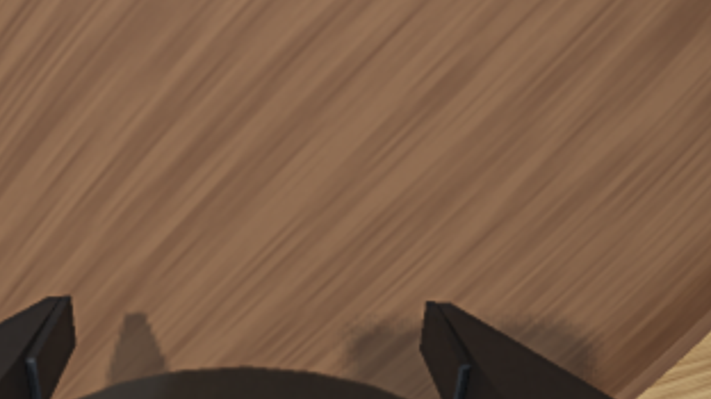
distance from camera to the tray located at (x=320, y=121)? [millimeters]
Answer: 171 millimetres.
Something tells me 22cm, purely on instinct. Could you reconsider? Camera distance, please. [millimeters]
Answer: It's about 171 millimetres away.
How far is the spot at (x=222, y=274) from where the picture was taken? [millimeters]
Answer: Roughly 181 millimetres from the viewpoint.
